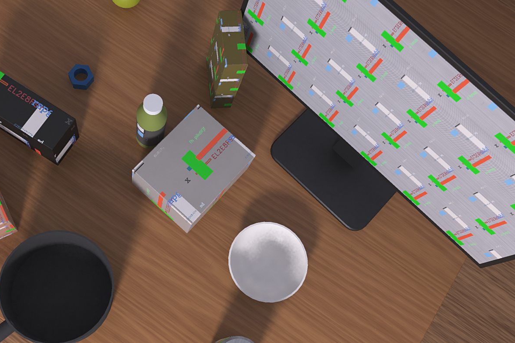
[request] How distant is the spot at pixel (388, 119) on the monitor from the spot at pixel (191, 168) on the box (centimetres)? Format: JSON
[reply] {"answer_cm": 31.6}
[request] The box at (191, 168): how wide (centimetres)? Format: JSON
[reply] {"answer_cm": 17.1}
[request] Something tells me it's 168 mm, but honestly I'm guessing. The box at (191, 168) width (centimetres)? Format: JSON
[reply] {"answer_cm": 17.1}
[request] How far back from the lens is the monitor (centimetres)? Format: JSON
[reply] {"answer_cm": 95.4}
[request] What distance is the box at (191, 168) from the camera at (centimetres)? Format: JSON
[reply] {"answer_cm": 105.3}
